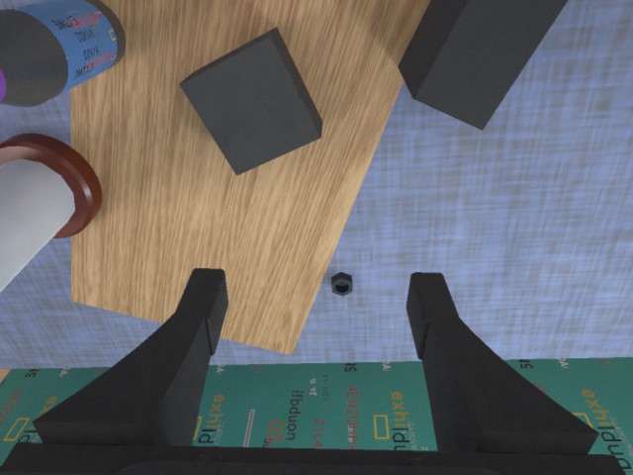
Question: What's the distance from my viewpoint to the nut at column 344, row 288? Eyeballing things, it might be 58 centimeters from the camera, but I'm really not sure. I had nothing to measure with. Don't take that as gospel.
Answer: I'd say 42 centimeters.

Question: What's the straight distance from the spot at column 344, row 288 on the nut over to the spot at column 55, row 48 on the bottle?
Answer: The distance is about 29 centimeters.

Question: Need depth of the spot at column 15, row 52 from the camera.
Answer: Depth: 22 centimeters.

